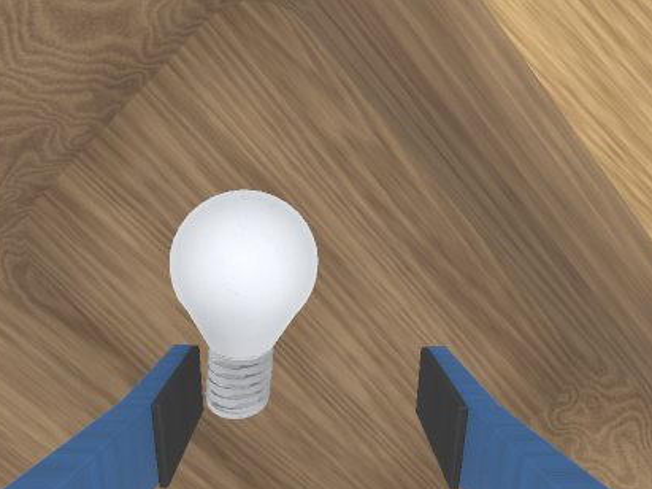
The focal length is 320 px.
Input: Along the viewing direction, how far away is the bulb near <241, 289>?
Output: 3.7 inches
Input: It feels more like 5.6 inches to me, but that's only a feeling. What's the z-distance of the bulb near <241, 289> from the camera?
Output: 3.7 inches
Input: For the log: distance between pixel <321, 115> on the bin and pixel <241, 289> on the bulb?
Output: 3.3 inches
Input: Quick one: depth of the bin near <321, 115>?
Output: 5.3 inches
